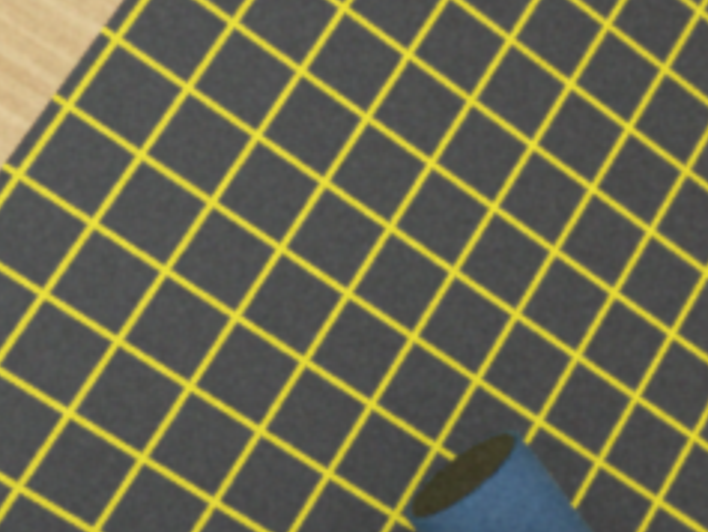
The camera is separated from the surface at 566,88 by 21 centimeters.
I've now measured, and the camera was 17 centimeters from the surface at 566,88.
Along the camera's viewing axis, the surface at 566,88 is 17 centimeters out.
